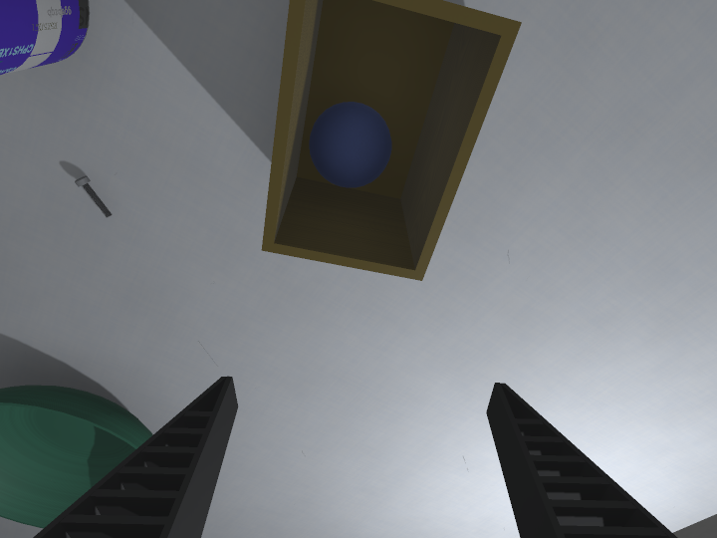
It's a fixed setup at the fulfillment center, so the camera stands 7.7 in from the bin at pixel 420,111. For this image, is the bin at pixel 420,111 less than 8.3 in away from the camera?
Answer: Yes
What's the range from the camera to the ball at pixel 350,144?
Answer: ~6.6 in
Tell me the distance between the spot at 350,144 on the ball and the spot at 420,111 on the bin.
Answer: ~2 in
